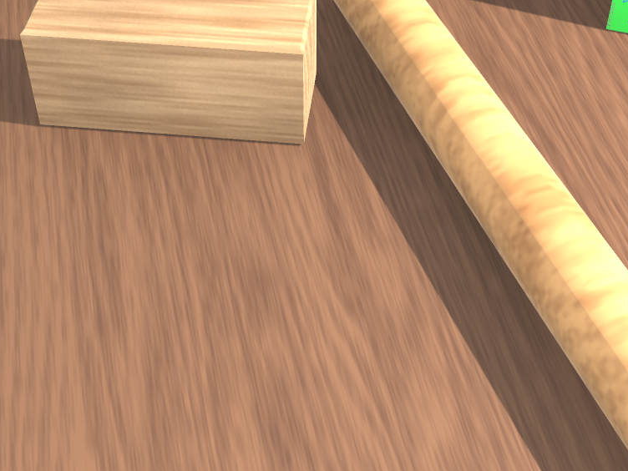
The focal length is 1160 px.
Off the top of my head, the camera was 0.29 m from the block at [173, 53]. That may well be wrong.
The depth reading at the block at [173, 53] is 0.34 m.
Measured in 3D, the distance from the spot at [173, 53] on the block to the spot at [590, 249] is 0.13 m.
